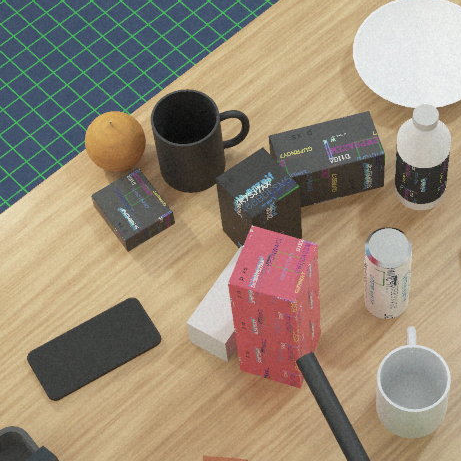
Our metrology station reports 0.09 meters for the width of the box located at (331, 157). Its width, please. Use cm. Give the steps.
Physical size = 9.0 cm (your figure)
No estimate is needed, so the answer is 9.0 cm.
